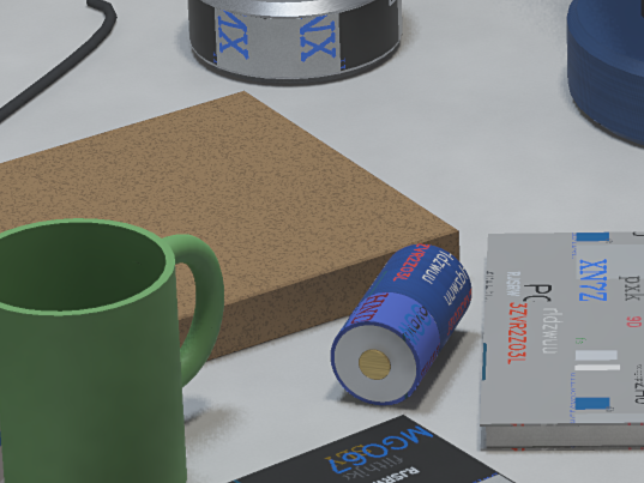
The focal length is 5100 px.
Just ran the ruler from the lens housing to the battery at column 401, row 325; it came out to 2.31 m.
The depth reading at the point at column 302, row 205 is 2.45 m.
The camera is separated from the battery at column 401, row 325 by 2.31 m.
